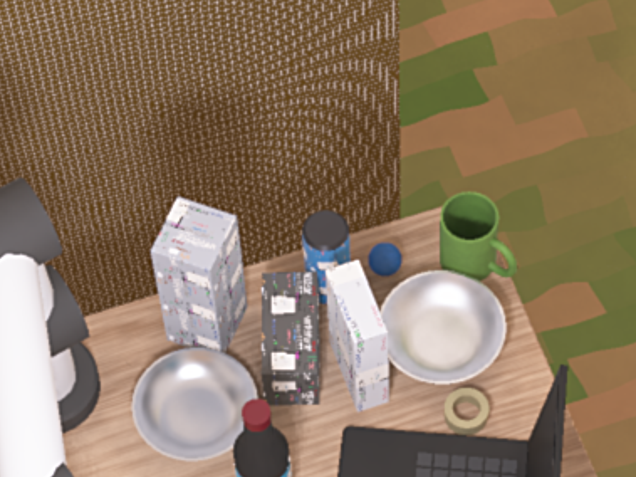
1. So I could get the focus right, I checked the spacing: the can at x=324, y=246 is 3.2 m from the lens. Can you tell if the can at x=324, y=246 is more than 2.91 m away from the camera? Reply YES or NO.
YES.
